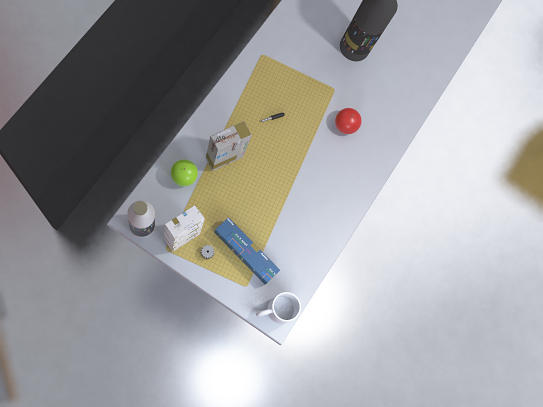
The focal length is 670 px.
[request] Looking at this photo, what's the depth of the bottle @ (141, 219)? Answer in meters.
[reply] 1.52 meters
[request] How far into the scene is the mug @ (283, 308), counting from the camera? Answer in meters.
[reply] 1.68 meters
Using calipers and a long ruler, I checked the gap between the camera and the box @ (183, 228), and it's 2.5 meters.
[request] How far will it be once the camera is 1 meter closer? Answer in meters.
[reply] 1.5 meters
